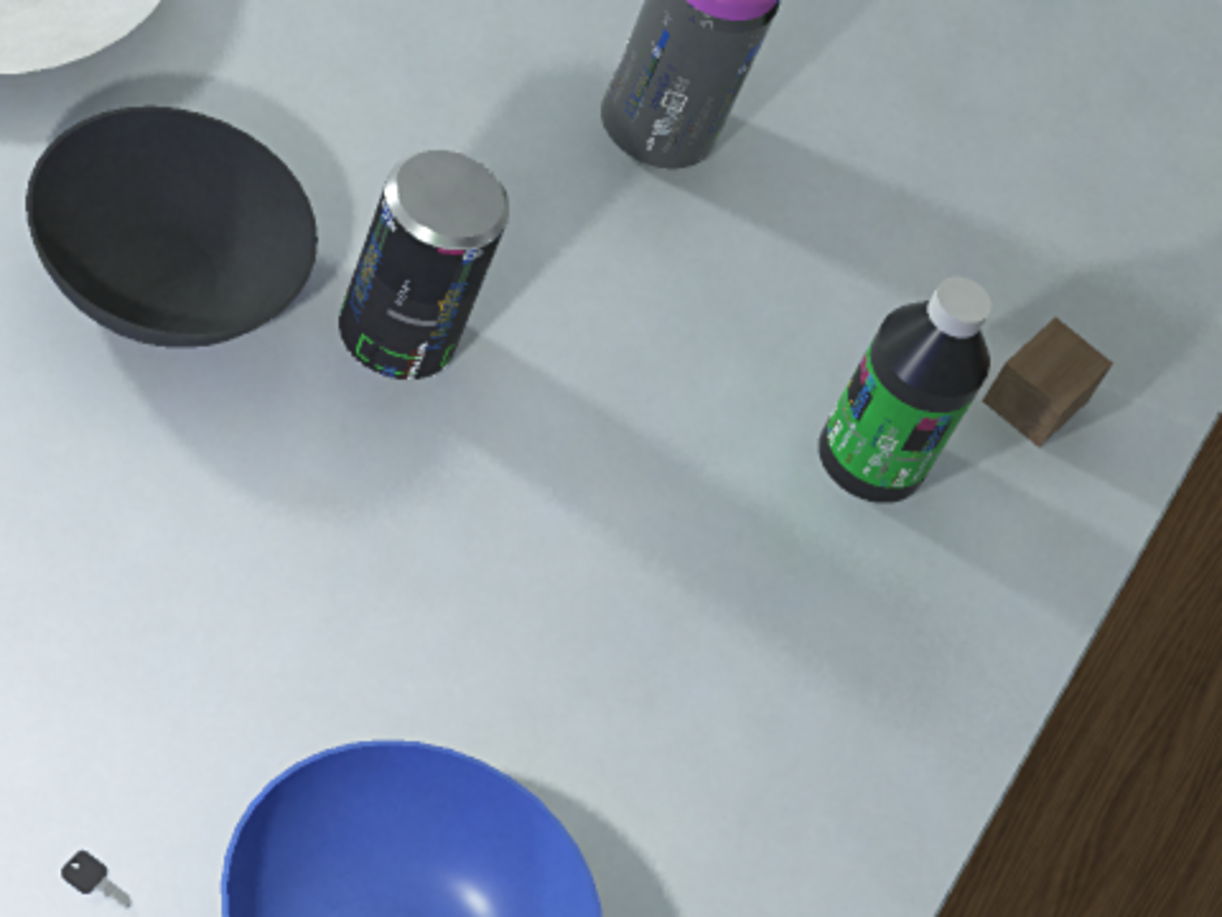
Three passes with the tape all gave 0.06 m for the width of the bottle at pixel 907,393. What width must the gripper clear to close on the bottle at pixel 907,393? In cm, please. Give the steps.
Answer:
Actual size = 6.0 cm (given)
So the width is 6.0 cm.
